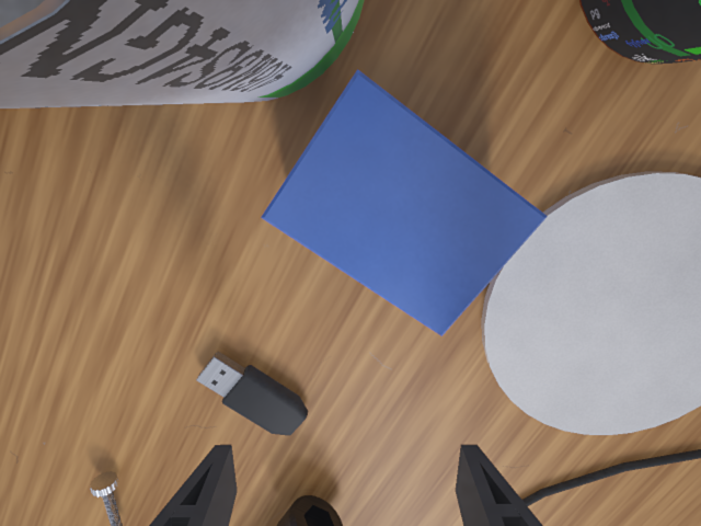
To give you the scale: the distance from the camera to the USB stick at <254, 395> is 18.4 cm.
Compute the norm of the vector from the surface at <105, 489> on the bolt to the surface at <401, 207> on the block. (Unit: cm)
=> 19 cm.
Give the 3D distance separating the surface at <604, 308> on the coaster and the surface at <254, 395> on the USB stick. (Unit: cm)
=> 14.5 cm.
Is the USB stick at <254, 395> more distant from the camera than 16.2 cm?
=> Yes.
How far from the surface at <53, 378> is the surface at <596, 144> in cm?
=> 23.7 cm.
